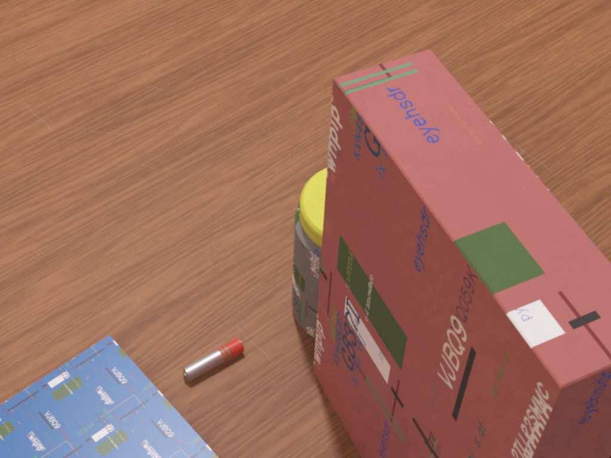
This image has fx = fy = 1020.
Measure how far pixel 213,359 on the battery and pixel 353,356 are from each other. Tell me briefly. About 5 in apart.
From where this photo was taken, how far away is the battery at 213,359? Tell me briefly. 27.6 in or so.
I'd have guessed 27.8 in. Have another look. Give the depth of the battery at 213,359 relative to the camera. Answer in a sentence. The battery at 213,359 sits about 27.6 in away.
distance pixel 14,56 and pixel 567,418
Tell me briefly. Close to 25.7 in.
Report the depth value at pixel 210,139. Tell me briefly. Roughly 33.5 in.
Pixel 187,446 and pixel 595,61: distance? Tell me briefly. Around 20.6 in, point to point.
